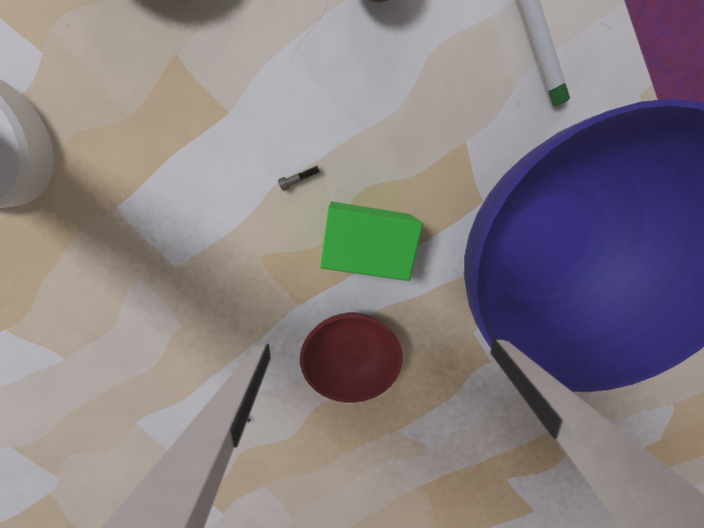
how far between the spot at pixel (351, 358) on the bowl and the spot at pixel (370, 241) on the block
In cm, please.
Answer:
A string stretched from the spot at pixel (351, 358) on the bowl to the spot at pixel (370, 241) on the block would measure 12.2 cm.
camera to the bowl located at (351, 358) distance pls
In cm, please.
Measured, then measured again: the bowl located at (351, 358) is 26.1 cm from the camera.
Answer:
Seen from the camera, the bowl located at (351, 358) lies at a depth of 26.1 cm.
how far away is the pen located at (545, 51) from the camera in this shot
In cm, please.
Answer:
The range from the camera to the pen located at (545, 51) is 18.9 cm.
